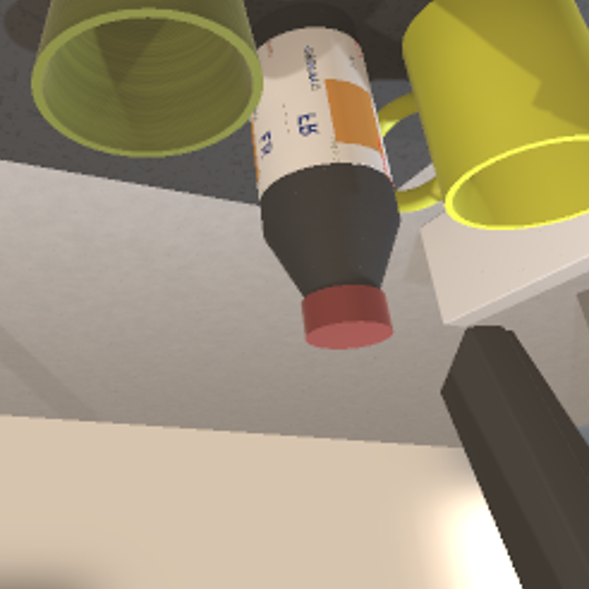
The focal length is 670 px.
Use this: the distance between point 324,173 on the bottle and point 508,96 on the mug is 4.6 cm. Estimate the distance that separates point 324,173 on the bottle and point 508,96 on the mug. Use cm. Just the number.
4.6
